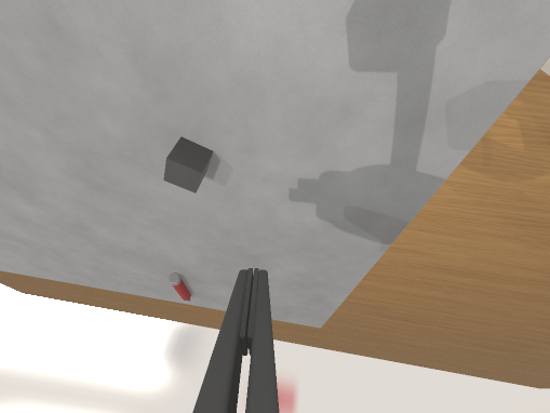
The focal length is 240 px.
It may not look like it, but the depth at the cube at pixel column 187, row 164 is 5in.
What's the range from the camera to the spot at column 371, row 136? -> 4.6in.
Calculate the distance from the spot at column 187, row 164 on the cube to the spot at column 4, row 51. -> 3.8in.
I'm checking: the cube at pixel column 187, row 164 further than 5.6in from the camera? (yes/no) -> No.
